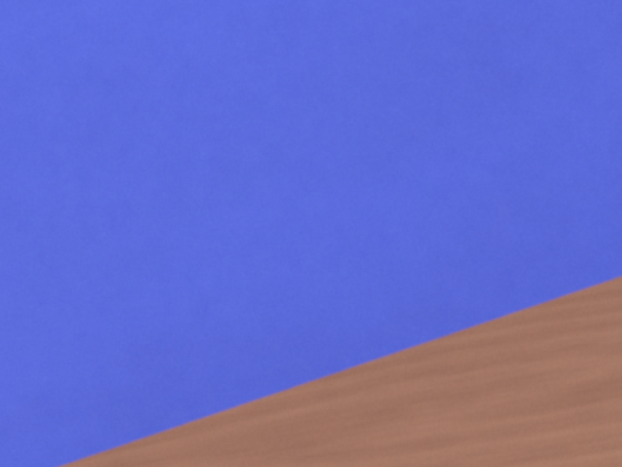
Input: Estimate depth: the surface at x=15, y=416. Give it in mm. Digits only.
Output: 392
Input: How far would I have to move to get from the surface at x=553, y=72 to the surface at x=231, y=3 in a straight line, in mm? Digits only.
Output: 63
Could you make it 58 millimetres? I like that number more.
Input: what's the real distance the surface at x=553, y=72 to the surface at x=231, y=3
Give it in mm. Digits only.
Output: 63
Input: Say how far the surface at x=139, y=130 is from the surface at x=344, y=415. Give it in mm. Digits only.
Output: 108
